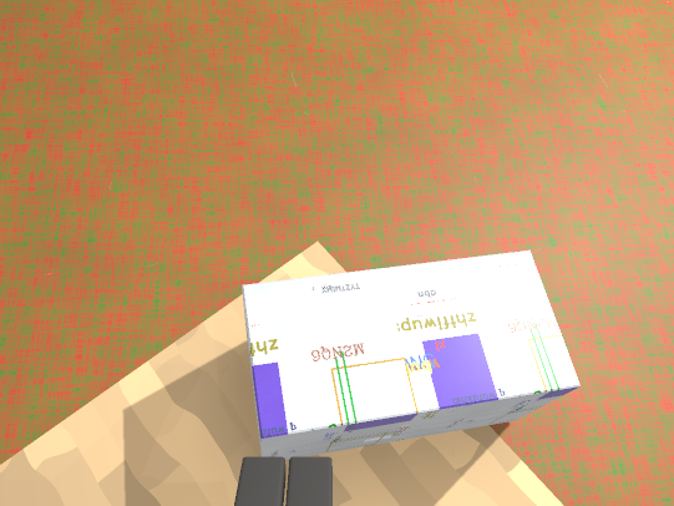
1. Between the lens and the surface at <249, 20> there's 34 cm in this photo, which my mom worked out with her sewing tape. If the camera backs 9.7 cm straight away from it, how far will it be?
43.7 cm
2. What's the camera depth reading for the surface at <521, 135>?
32.1 cm
